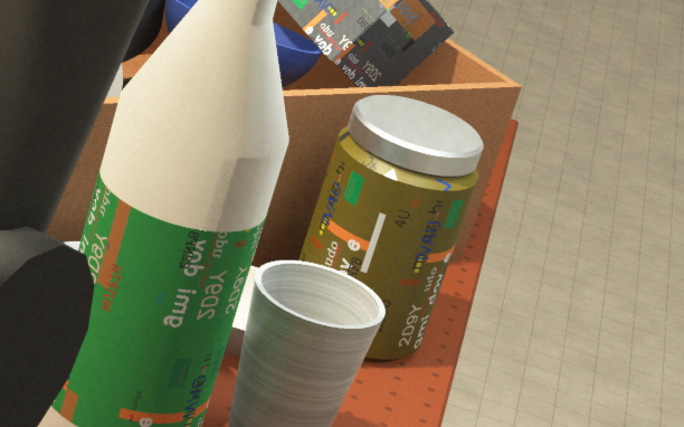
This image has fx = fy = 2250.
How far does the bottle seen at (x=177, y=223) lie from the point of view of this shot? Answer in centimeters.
95.6 cm.
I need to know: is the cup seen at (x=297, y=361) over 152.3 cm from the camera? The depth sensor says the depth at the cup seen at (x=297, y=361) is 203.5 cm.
Yes.
